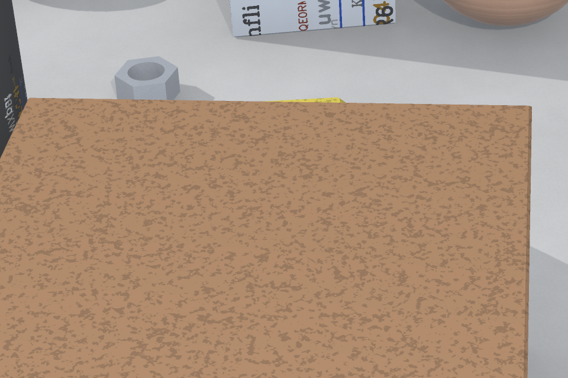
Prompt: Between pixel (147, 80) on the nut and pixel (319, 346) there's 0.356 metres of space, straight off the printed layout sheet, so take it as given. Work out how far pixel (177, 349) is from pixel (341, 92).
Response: I get 0.338 metres.

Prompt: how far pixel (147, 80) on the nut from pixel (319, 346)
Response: I get 0.356 metres.

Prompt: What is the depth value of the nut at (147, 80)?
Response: 0.835 metres.

